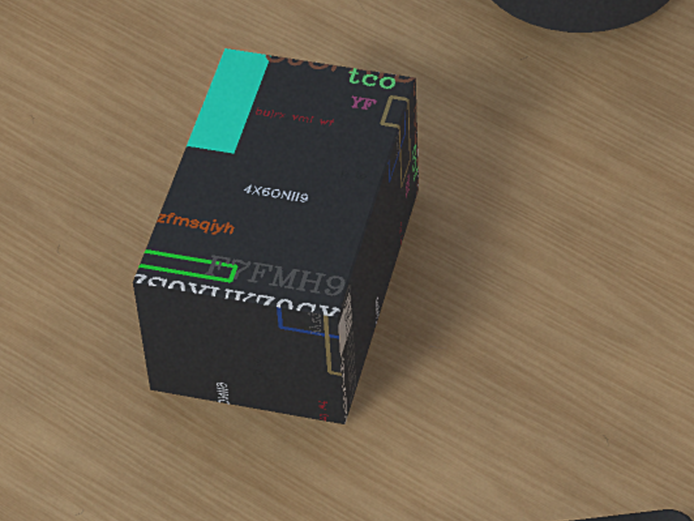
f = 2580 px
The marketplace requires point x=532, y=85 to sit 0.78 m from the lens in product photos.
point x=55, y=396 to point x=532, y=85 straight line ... 0.25 m
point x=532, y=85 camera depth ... 1.07 m
